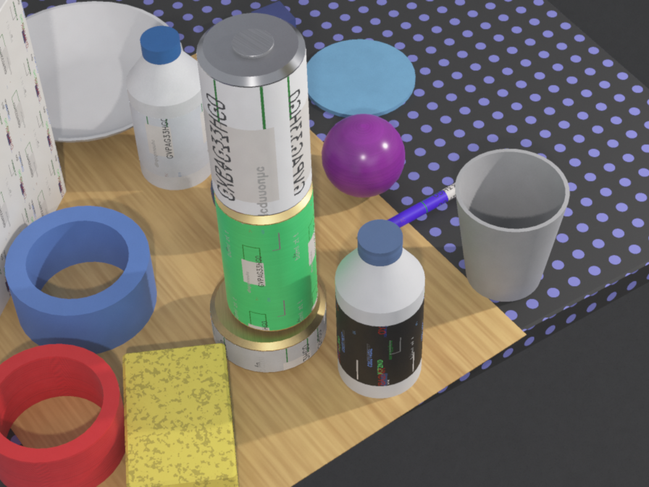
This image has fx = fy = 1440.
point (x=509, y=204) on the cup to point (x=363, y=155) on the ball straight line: 11.8 centimeters
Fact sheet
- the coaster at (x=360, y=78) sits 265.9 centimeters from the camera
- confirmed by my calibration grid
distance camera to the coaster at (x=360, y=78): 265.9 centimeters
